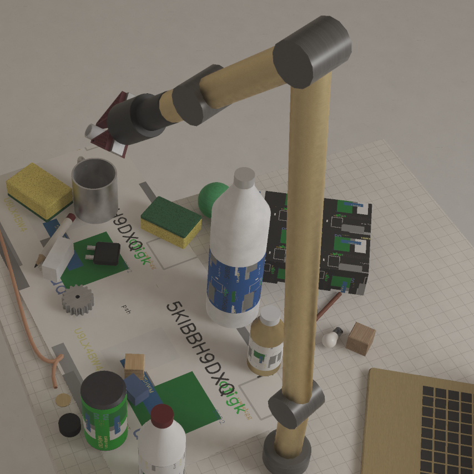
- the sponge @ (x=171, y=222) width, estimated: 0.07 m
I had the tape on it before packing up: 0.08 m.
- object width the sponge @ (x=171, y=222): 0.08 m
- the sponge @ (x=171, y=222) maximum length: 0.12 m
